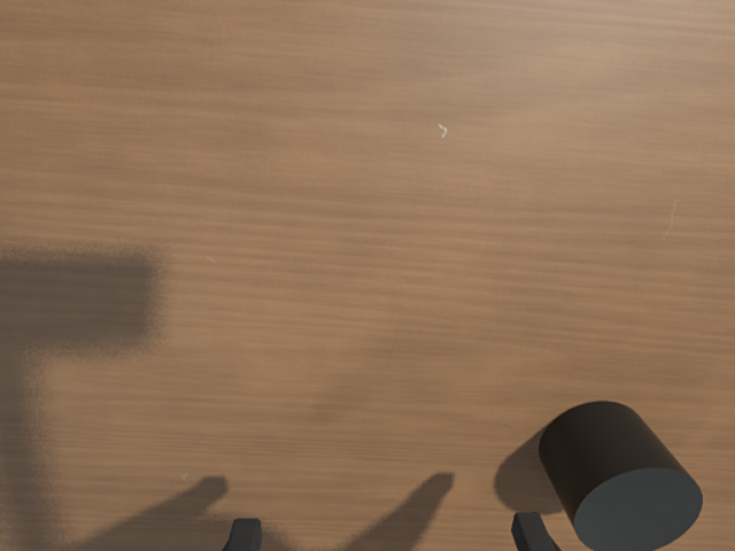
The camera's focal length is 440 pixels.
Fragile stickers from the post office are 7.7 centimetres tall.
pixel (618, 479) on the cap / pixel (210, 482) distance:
14.2 centimetres.
